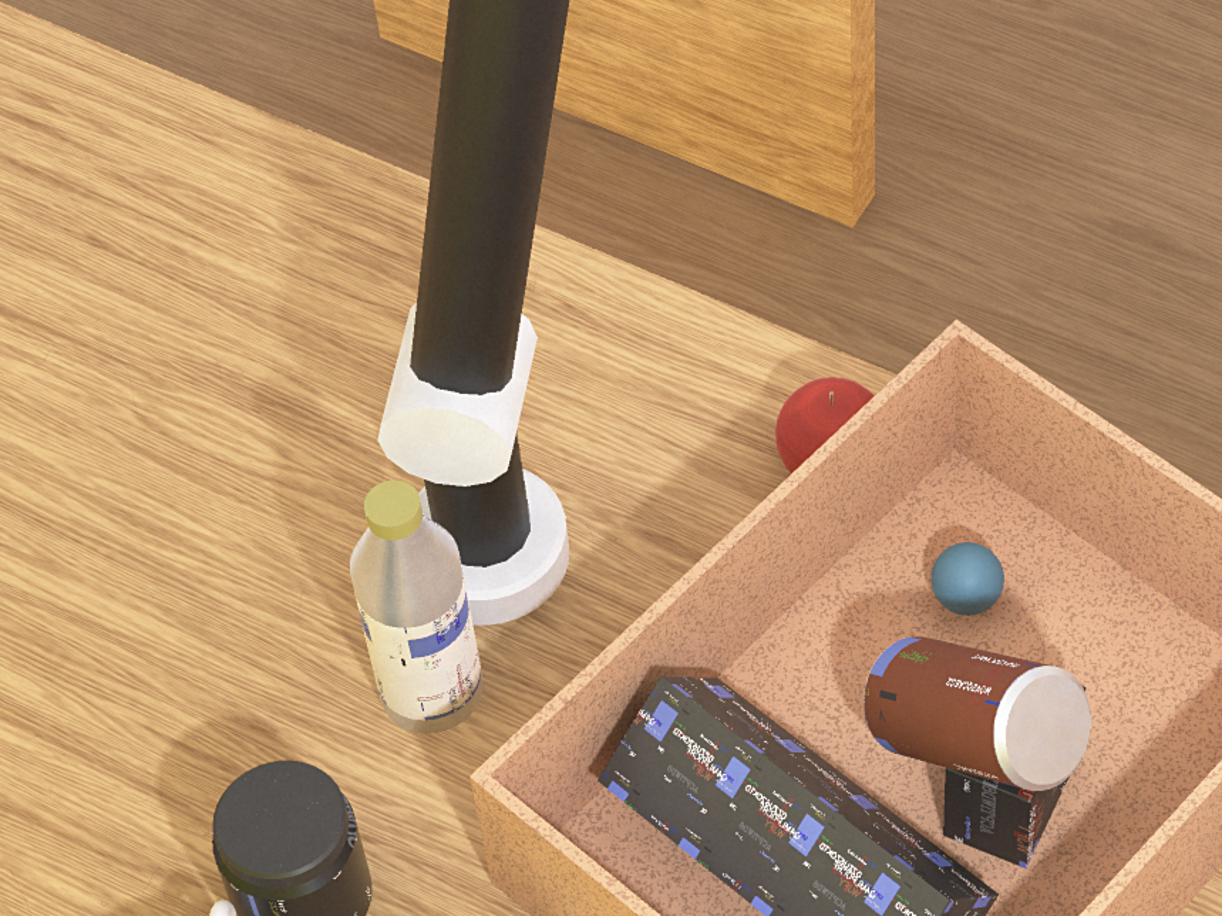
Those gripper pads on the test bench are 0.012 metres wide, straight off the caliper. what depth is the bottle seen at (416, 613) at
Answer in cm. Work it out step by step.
Real size ≈ 5.8 cm
Endpoints: (362, 618), (466, 594)
Size in pixels = √((466 − 362)² + (618 − 594)²) = 107 px
Focal length ≈ 3240 px
Depth = focal length × real size / size in pixels = 3240 × 5.8 / 107 = 175.6 cm
